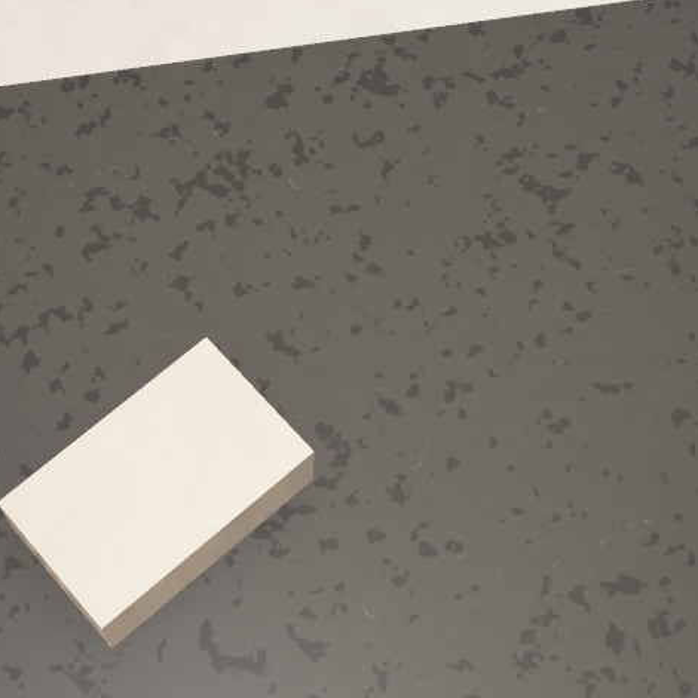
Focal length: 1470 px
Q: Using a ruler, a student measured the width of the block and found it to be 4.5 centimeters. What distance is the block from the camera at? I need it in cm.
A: Approx. 36.1 centimeters
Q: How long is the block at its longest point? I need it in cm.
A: Approx. 6.8 centimeters
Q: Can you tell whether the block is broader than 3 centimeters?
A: Yes
